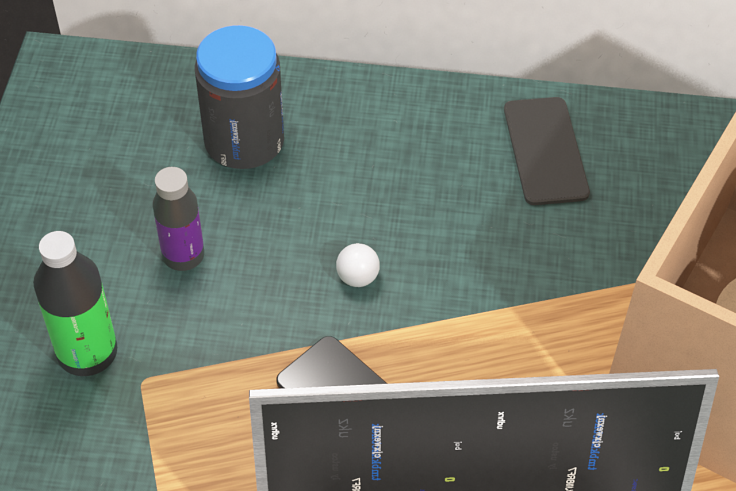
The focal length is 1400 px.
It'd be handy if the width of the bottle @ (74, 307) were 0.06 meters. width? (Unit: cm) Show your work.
Depth ≈ 124.9 cm
Edge pixels: (42, 312), (104, 293)
Size in pixels = √((104 − 42)² + (312 − 293)²) = 65 px
Physical size = depth × size in pixels ÷ focal length = 124.9 × 65 ÷ 1400 = 5.8 cm
